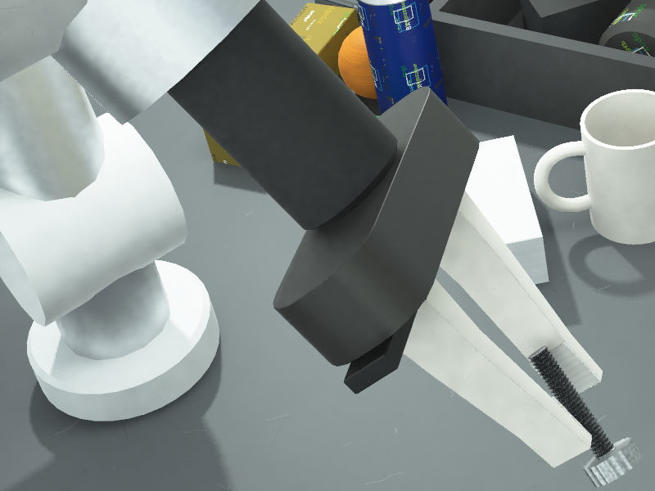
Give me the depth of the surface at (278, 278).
1112 mm.
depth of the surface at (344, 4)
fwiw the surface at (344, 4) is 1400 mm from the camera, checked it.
1400 mm.
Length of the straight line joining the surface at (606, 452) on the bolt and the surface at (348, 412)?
515 mm.
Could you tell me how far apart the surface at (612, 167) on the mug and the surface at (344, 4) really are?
414 mm.
